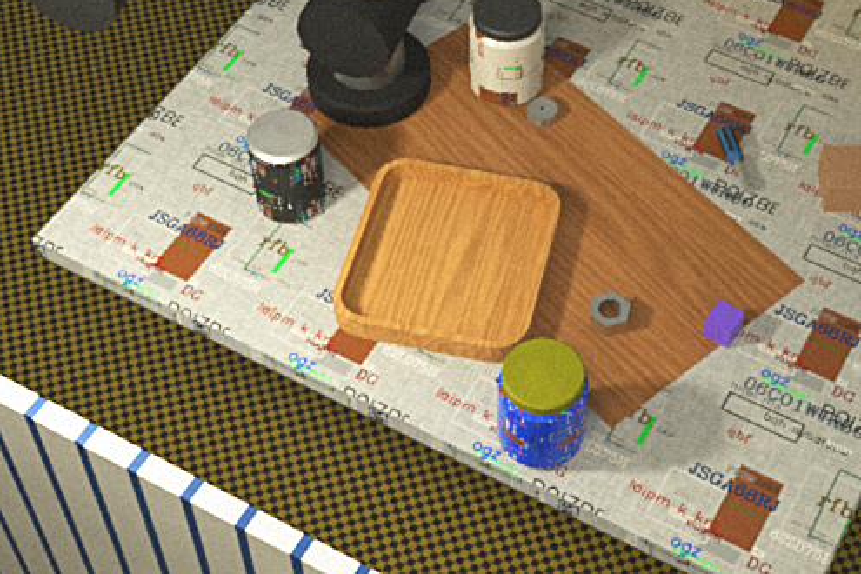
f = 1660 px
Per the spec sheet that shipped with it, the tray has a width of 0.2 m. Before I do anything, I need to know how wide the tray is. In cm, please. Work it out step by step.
Physical size ≈ 20.0 cm, as given
So the width is 20.0 cm.
